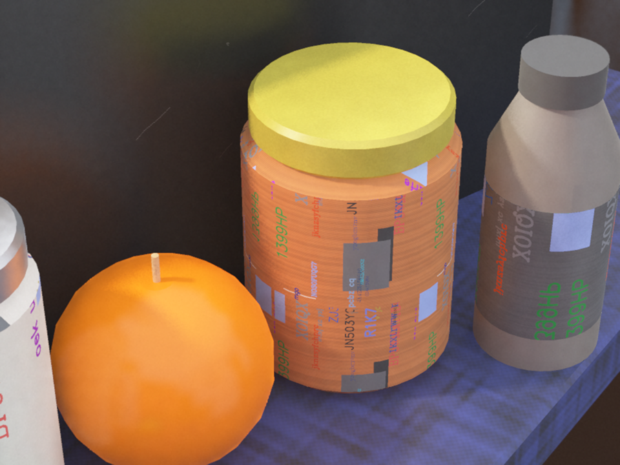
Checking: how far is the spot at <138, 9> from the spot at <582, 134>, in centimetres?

15.6

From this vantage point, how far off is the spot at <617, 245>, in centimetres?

62.6

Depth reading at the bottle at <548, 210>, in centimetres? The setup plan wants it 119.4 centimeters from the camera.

51.8

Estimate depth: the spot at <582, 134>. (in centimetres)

51

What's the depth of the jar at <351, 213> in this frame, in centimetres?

49.6

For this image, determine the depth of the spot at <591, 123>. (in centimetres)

51

